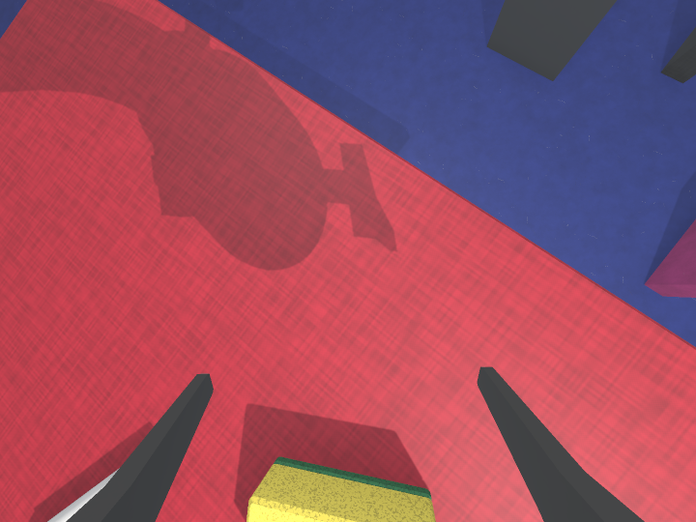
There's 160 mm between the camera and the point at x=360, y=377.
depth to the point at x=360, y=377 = 160 mm
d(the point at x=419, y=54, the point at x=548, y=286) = 1271 mm
